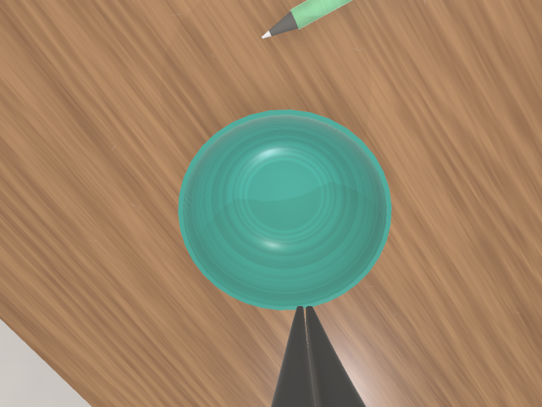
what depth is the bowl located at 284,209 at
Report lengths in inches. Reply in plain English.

I'd estimate 11.9 inches.

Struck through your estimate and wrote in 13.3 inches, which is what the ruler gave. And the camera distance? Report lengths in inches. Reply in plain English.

Based on your figure, 13.3 inches.

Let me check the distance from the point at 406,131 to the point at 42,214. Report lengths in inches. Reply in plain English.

It comes to 12.5 inches.

